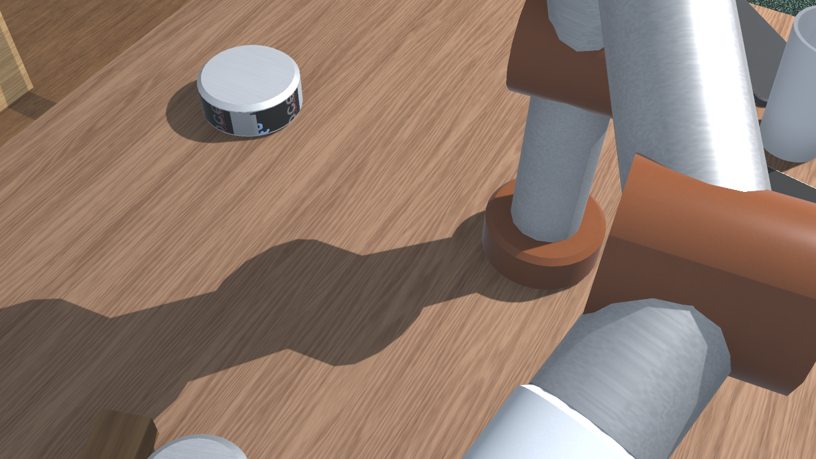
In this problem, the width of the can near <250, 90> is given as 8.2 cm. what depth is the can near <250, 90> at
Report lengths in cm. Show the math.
Real size ~ 8.2 cm (from the question)
Edges: (200, 99), (300, 81)
Apparent size = sqrt((300 - 200)**2 + (99 - 81)**2) = 102 px
Focal length ~ 800 px
Distance from the camera = focal length * real size / apparent size = 800 * 8.2 / 102 = 64.3 cm
